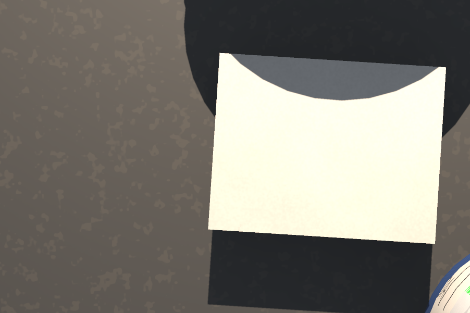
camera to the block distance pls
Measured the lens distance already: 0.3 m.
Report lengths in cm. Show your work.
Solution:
Depth = 30.0 cm (given)
Answer: 30.0 cm
